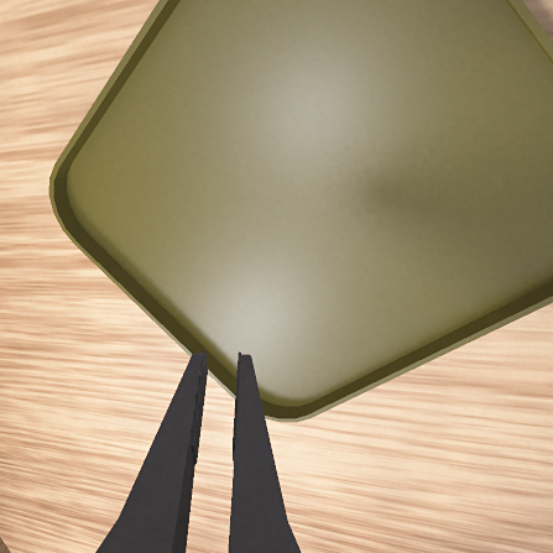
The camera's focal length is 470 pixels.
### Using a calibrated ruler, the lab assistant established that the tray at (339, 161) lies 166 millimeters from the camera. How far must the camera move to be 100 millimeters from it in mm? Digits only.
66

